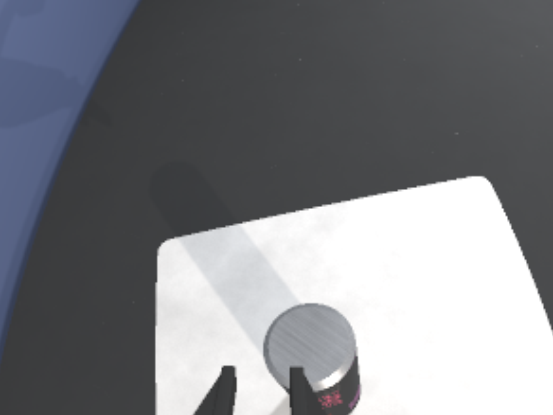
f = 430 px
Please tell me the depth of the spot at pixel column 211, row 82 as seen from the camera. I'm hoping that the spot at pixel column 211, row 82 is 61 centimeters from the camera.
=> roughly 62.2 centimeters
